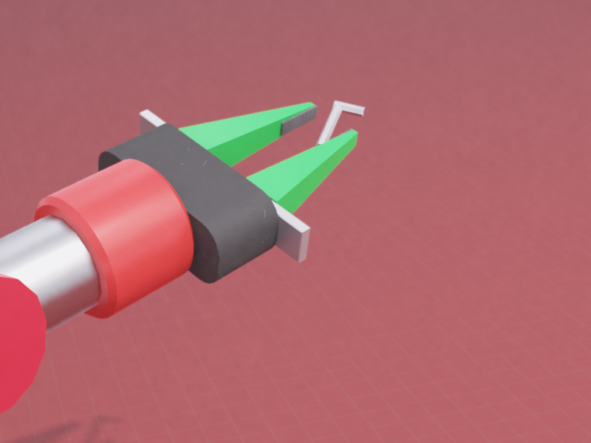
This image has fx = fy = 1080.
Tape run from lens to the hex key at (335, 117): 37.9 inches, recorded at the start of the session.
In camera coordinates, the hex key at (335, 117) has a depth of 37.9 inches.
